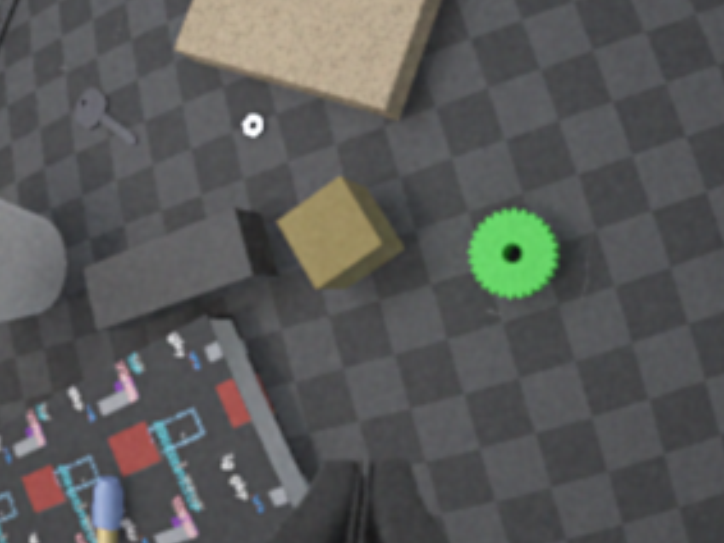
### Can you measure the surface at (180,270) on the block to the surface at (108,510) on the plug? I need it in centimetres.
About 13.8cm

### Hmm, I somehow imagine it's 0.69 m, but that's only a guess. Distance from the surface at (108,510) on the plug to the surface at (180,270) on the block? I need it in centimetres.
About 13.8cm

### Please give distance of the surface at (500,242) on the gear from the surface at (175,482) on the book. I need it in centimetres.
About 20.9cm

